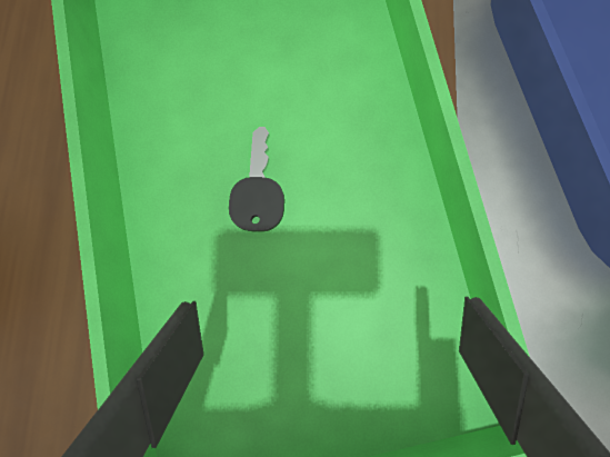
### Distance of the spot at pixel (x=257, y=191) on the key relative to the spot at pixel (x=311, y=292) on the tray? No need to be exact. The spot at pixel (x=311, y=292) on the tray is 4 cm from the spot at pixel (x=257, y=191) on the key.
Straight-line distance, the spot at pixel (x=311, y=292) on the tray to the spot at pixel (x=257, y=191) on the key: 4 cm.

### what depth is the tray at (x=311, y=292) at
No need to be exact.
Measured from the camera, the tray at (x=311, y=292) is 13 cm away.

